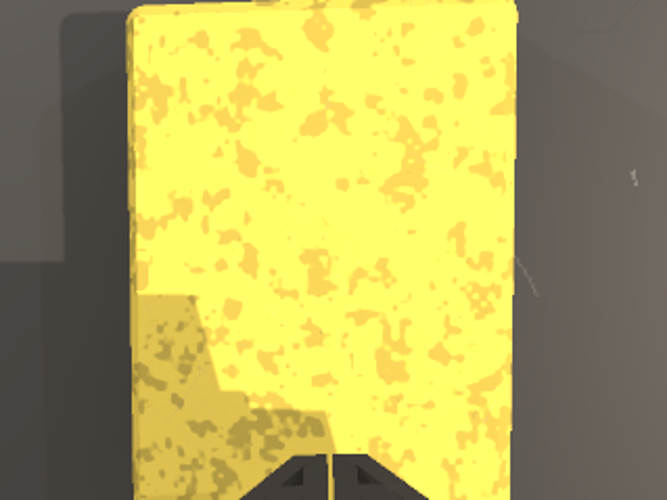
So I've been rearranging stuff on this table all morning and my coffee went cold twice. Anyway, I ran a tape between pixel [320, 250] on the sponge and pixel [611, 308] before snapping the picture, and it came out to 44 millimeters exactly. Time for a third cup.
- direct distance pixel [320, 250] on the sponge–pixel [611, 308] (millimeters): 44
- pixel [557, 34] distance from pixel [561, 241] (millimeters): 29
